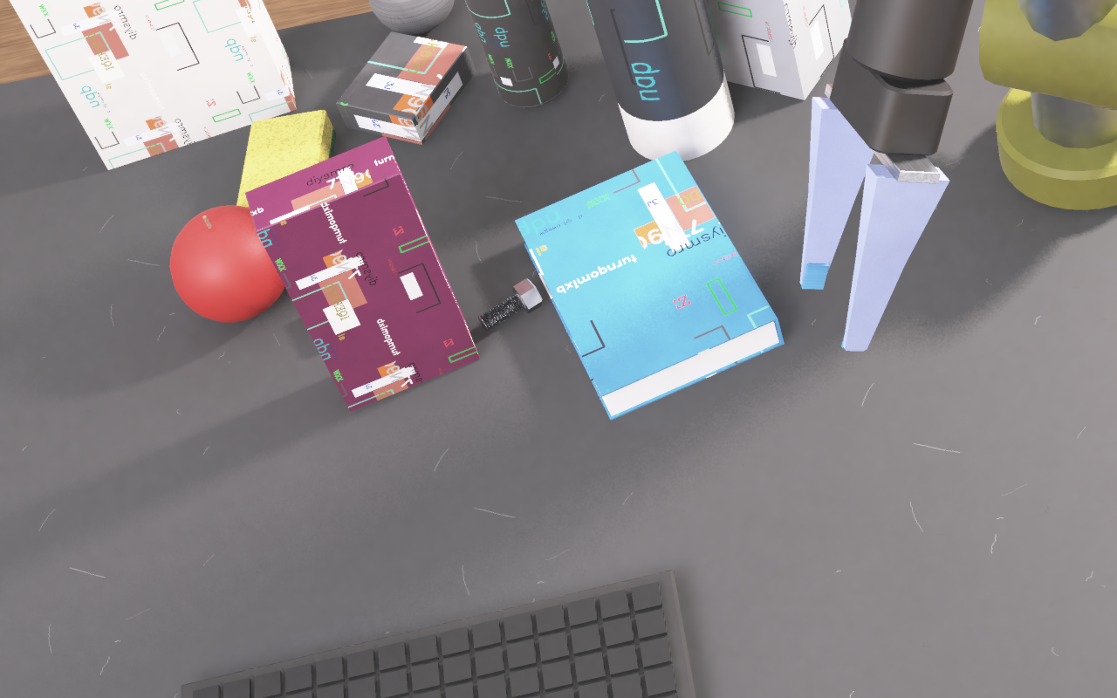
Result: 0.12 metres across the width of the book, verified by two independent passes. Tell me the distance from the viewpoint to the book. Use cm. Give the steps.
Actual size ≈ 12.0 cm (your figure)
Edge pixels: (564, 324), (730, 242)
Size in the image = sqrt((730 - 564)^2 + (324 - 242)^2) = 185 px
Focal length ≈ 2070 px
Depth = focal length * actual size / size in the image = 2070 * 12.0 / 185 = 134.3 cm
